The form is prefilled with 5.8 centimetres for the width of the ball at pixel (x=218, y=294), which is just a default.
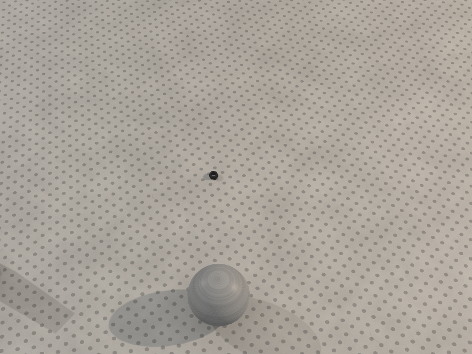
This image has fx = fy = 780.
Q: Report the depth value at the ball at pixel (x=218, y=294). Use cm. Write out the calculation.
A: Real span: about 6.3 cm
Edges: (187, 295), (249, 295)
Span in the image = 249 - 187 = 62 px
Depth = focal length * real span / span in the image = 780 * 6.3 / 62 = 79.3 cm
